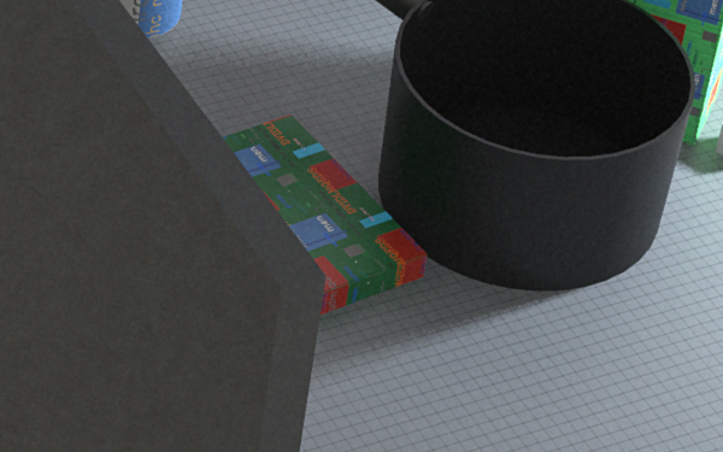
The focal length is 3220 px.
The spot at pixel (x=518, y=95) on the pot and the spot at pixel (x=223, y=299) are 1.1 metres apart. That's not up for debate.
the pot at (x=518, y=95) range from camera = 2.6 metres
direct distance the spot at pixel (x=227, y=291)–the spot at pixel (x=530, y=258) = 0.9 metres
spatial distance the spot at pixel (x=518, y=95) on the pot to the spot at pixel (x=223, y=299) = 1.1 metres
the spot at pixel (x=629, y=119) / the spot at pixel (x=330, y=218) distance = 0.3 metres
